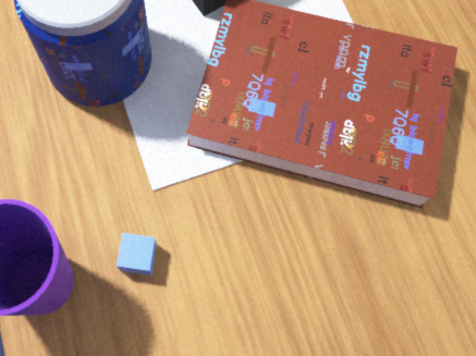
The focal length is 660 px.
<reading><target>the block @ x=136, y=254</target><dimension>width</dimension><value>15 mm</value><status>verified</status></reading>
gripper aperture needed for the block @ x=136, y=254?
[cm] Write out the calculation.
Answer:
True span = 1.5 cm (from the question)
There's nothing to calculate: the width is 1.5 cm.
